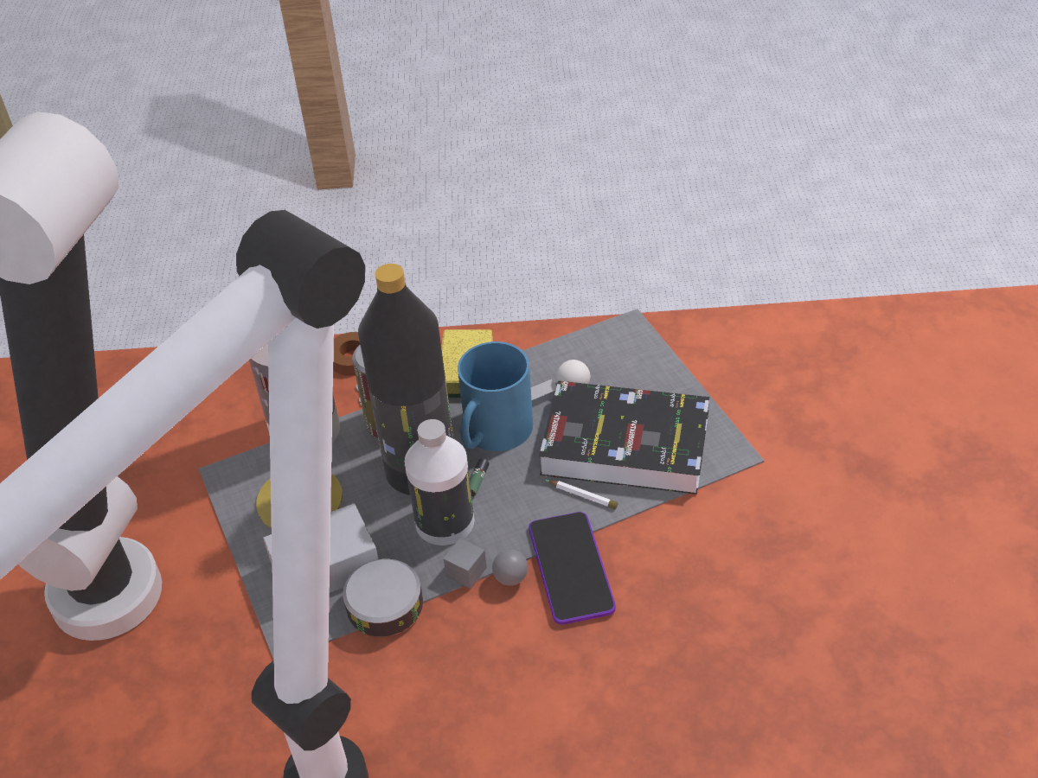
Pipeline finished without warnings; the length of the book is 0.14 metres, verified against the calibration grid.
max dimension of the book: 0.14 metres
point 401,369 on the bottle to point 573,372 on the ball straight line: 0.22 metres
